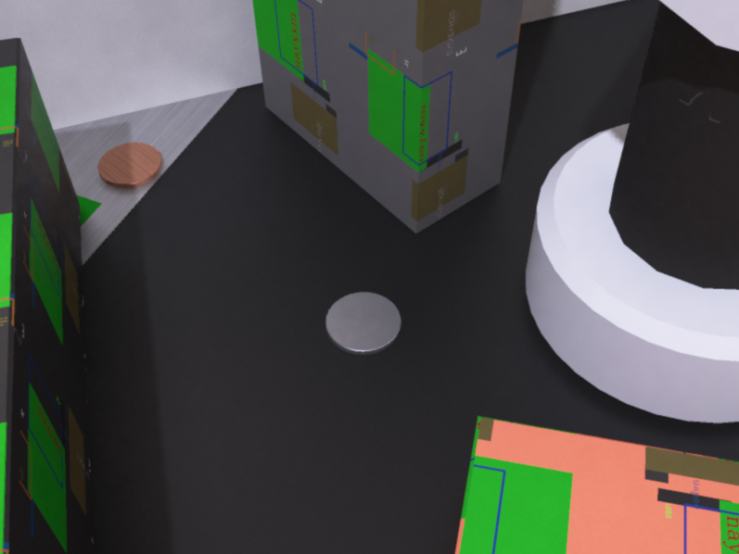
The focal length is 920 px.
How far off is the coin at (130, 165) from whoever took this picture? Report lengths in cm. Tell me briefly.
About 30.9 centimetres.
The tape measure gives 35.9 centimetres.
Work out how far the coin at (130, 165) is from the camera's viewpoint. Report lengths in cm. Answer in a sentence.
The camera is 35.9 centimetres from the coin at (130, 165).
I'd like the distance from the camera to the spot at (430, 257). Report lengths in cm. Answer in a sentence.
That's 32.9 centimetres.
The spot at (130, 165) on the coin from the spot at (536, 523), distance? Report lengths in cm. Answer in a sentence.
I get 21.8 centimetres.
